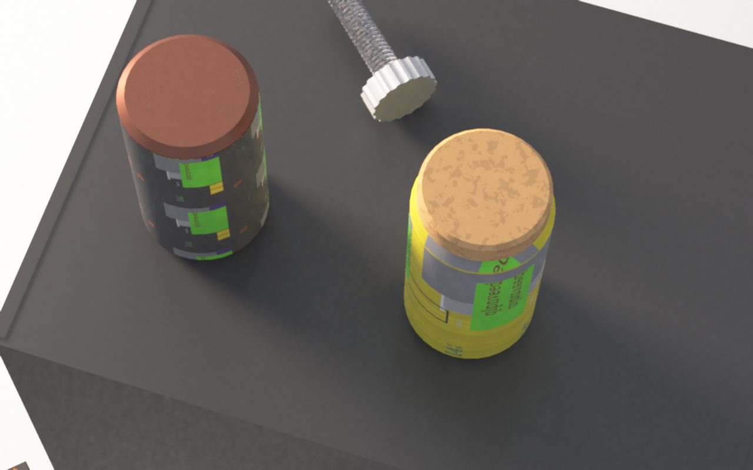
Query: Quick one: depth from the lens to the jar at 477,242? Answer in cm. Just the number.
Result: 82.2
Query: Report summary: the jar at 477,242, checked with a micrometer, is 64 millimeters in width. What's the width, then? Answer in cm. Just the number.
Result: 6.4
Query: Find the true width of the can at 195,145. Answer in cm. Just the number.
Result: 6.4
